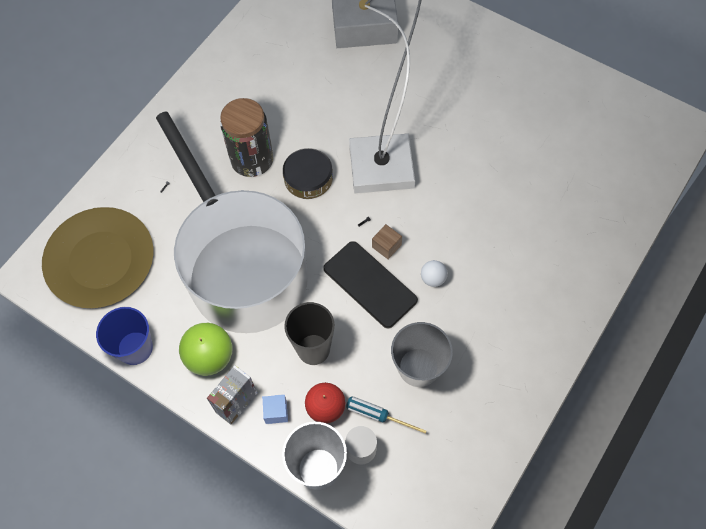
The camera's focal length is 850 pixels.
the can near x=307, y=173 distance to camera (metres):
1.4
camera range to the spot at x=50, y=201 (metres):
2.4
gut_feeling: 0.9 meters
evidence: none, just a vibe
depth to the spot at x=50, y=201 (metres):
2.4
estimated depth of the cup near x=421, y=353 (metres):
1.3
